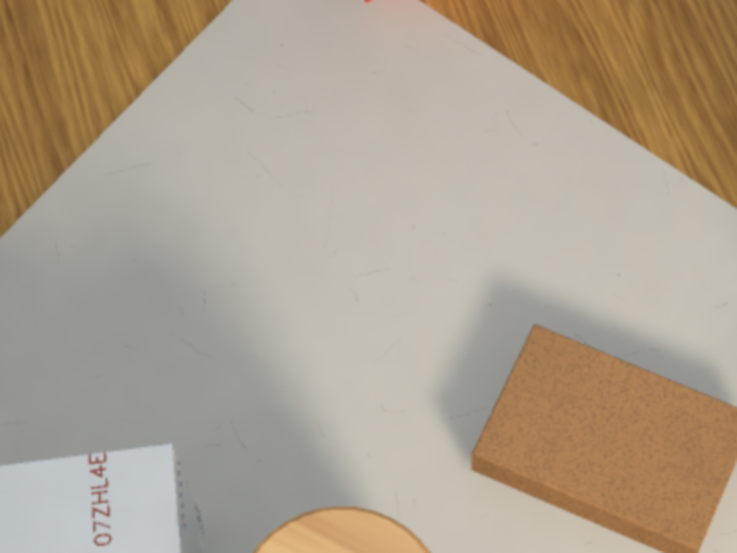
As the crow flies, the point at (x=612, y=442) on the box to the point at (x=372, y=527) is 0.15 metres.
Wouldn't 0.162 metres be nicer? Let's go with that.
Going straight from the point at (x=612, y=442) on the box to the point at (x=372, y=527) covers 0.15 metres.
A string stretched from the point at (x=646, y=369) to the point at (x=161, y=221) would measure 0.229 metres.
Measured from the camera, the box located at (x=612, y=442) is 0.742 metres away.
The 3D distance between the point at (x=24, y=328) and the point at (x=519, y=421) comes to 0.225 metres.
